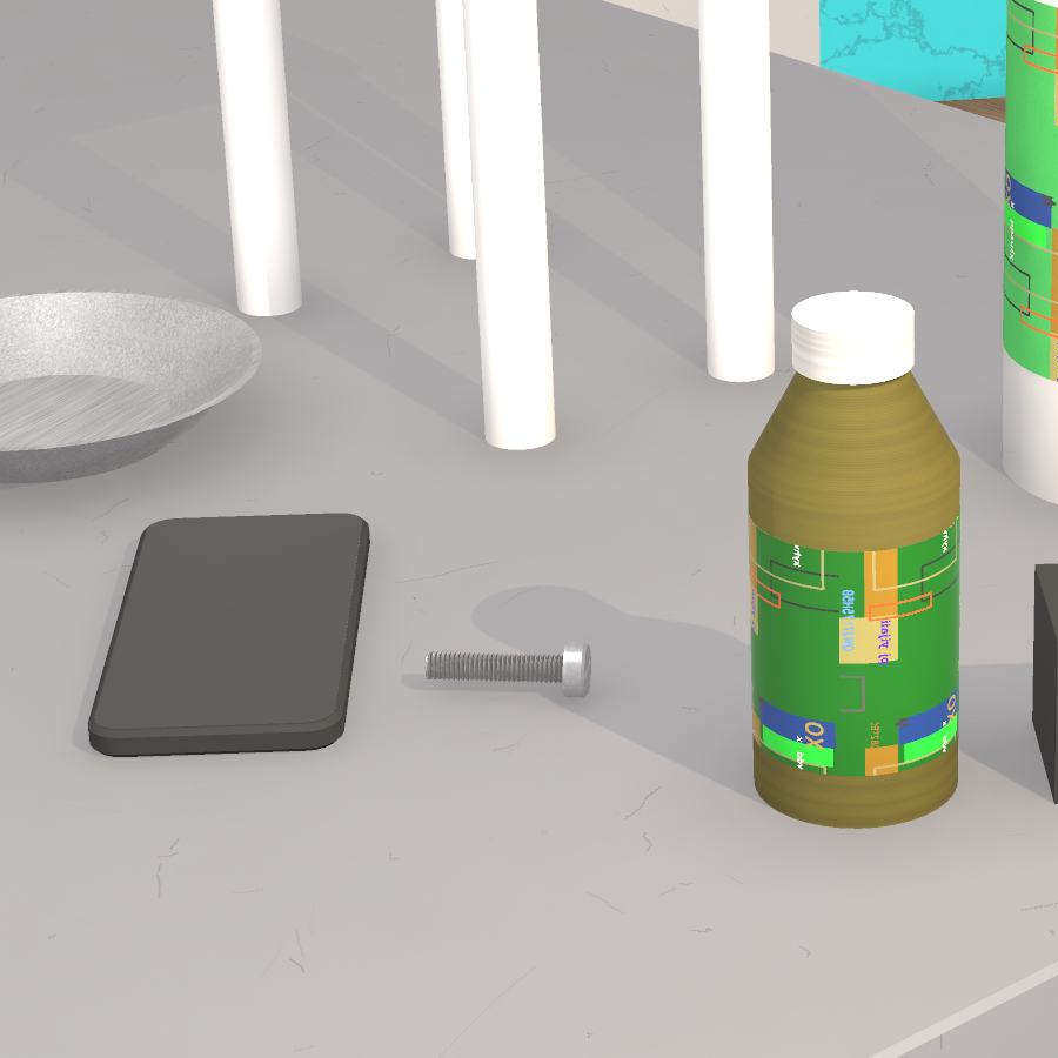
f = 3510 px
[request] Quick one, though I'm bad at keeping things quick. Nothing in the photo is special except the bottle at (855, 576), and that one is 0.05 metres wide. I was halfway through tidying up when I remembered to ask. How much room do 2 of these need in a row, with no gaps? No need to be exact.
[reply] Going by the figure you gave, it's 0.1 metres.
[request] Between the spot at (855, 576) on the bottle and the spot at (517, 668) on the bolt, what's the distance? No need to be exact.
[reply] I get 0.13 metres.
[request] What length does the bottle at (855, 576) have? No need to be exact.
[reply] It's 0.13 metres long.
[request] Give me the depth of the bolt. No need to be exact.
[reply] 0.91 metres.
